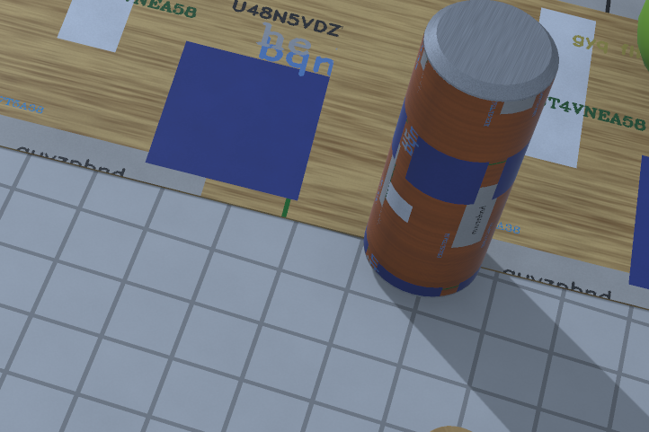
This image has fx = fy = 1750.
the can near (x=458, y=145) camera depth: 678 mm
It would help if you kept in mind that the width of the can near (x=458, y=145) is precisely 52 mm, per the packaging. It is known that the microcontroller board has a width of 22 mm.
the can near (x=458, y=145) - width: 52 mm
